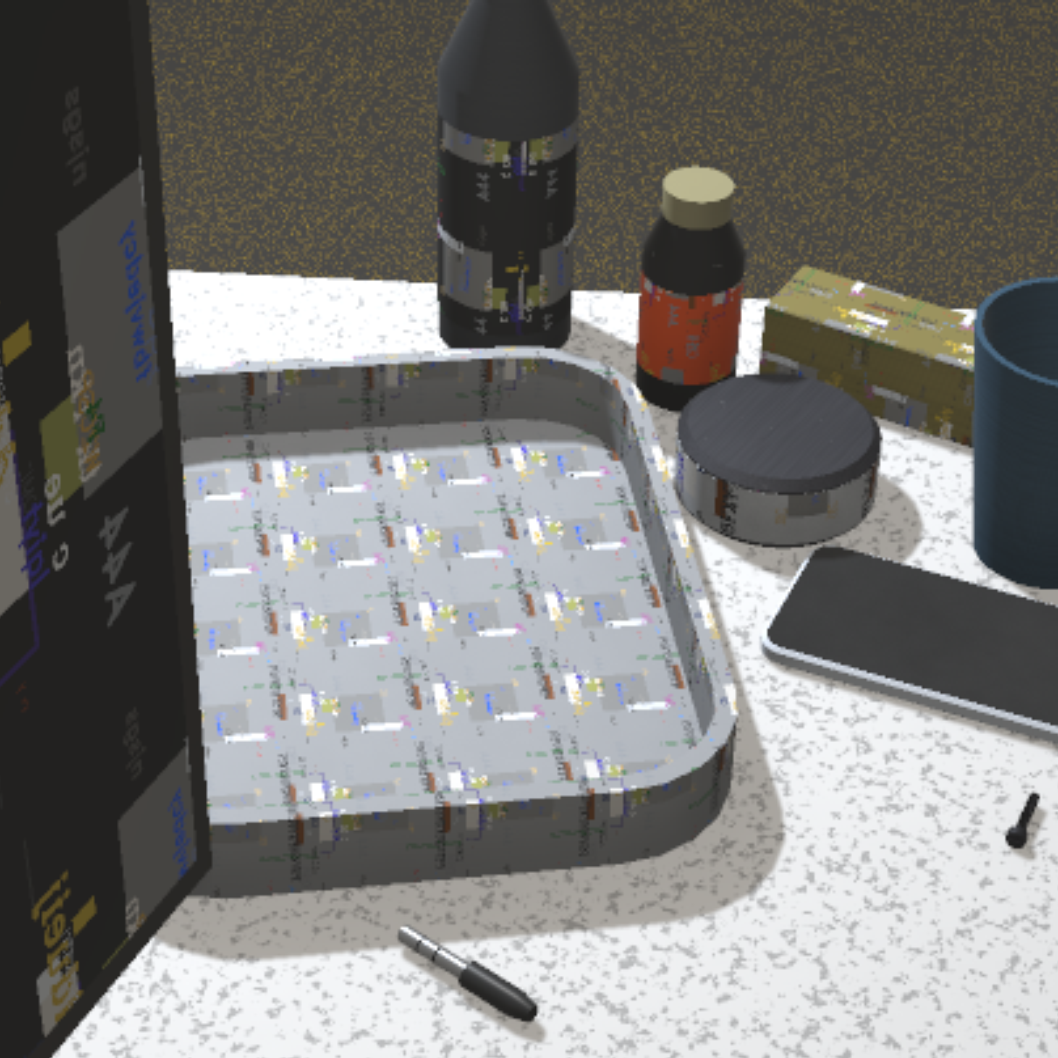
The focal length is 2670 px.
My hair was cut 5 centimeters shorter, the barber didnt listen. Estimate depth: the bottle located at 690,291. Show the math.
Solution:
True size ≈ 10.3 cm
Edges: (683, 404), (699, 169)
Size in the image = √((699 − 683)² + (404 − 169)²) = 236 px
Depth = focal length × true size / size in the image = 2670 × 10.3 / 236 = 116.5 cm
